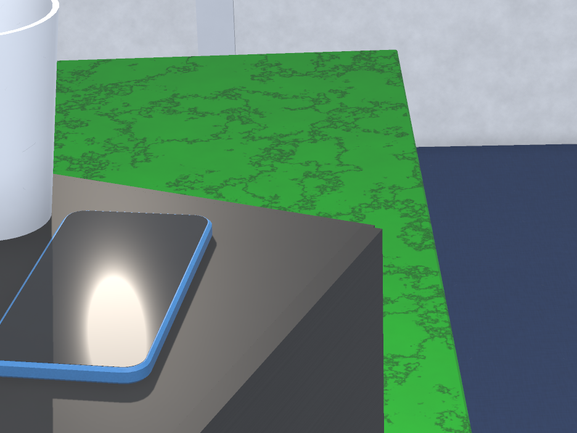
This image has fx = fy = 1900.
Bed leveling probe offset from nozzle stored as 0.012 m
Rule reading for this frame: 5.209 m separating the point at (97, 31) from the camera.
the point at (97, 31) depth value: 5.209 m
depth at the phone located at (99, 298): 1.094 m
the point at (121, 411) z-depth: 0.999 m
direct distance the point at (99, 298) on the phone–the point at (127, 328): 0.041 m
